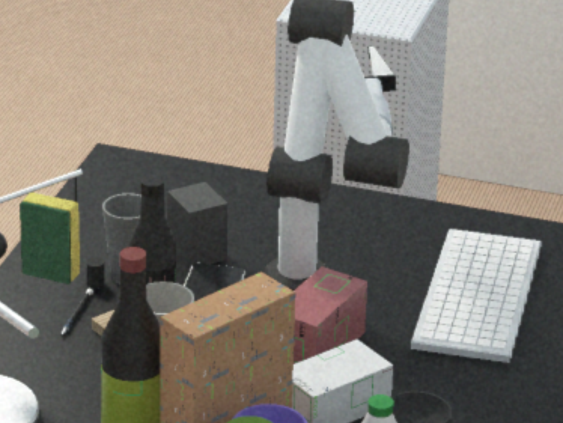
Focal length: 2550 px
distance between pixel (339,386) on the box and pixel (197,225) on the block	0.42m
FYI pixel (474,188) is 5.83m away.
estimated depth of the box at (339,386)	3.42m
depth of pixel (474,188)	5.83m
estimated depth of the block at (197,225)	3.77m
